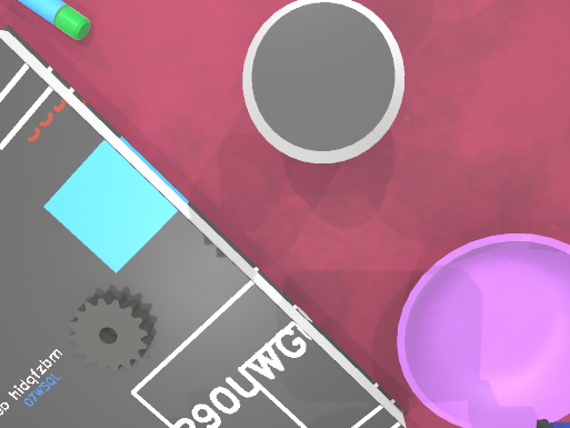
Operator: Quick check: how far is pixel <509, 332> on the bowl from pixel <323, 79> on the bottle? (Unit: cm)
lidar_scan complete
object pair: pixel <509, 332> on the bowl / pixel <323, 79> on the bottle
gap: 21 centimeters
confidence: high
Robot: 21
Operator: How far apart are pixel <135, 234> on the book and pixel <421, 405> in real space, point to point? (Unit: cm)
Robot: 19.8
